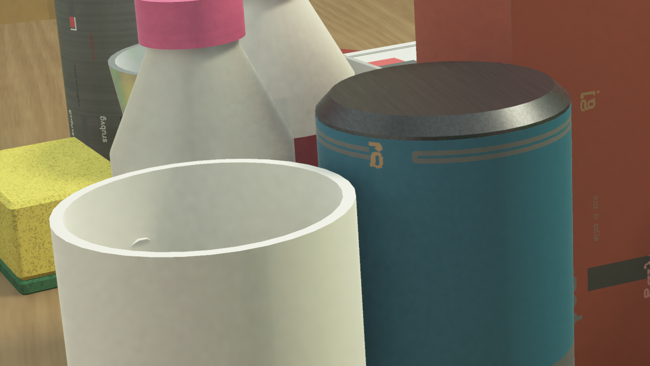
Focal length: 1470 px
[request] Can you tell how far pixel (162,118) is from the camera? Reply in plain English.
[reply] 0.398 m.
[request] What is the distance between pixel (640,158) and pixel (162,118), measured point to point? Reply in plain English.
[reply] Approximately 0.142 m.
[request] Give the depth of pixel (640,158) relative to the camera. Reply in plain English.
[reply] Looks like 0.432 m.
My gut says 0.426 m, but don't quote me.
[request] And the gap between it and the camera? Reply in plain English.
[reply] Roughly 0.432 m from the viewpoint.
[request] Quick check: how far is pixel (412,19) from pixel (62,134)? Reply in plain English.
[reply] About 0.344 m apart.
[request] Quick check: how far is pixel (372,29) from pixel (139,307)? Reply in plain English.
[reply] 0.76 m
